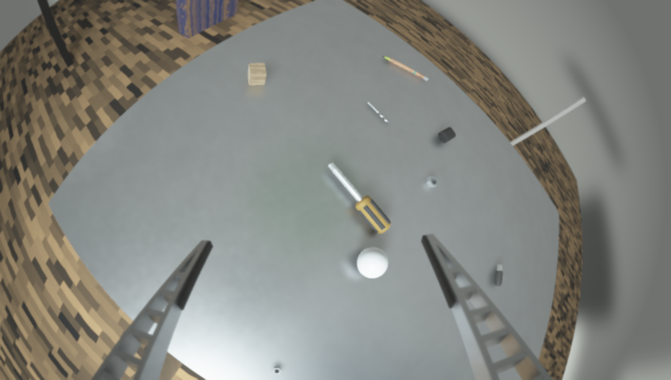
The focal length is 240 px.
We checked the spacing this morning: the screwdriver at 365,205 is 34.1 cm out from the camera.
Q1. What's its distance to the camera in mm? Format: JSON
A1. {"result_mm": 341}

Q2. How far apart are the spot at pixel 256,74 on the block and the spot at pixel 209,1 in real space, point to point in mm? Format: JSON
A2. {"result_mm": 1639}

